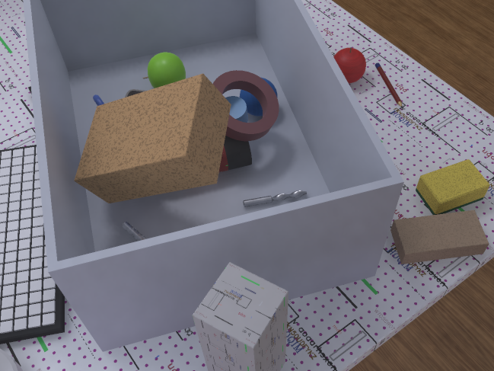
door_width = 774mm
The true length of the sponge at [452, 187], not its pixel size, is 100mm.
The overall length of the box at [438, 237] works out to 132mm.
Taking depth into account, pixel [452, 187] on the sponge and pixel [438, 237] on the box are 93mm apart.
